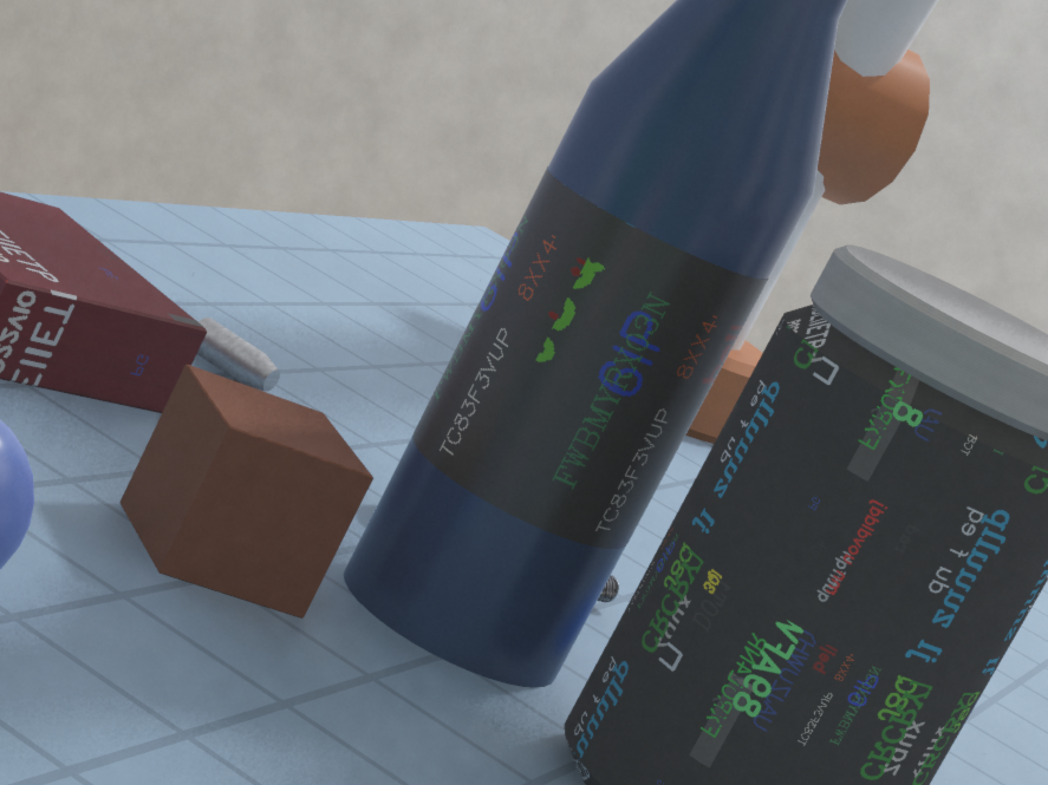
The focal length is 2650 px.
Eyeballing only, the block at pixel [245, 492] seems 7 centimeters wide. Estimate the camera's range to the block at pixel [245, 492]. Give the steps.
Physical size ≈ 5.3 cm
Endpoints: (145, 447), (341, 540)
Size in pixels = √((341 - 145)² + (540 - 447)²) = 217 px
Distance from the camera = focal length × physical size / size in pixels = 2650 × 5.3 / 217 = 64.7 cm
